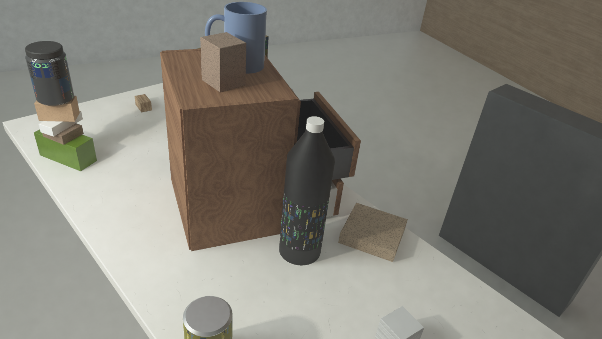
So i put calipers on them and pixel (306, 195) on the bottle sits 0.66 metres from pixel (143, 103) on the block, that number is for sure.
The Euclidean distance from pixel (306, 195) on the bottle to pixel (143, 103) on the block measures 0.66 metres.
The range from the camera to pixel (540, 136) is 1.651 metres.
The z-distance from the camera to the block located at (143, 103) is 1.225 metres.
